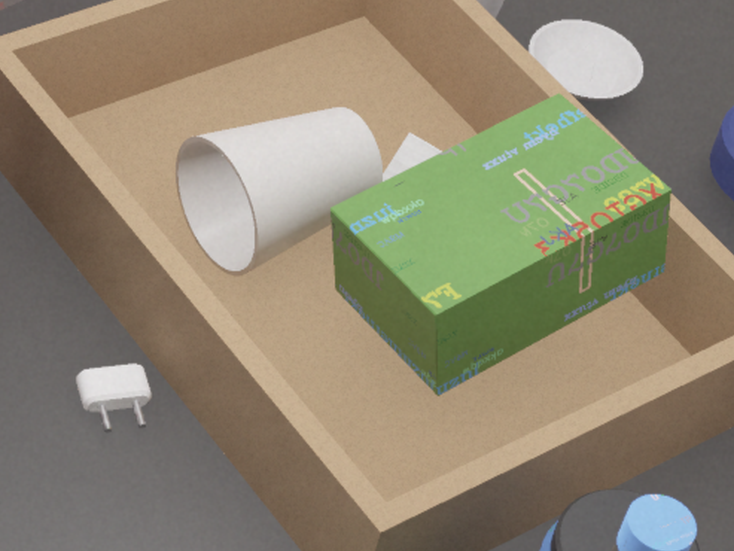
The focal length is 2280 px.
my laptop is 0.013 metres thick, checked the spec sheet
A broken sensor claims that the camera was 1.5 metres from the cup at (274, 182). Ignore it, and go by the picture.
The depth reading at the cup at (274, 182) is 1.28 metres.
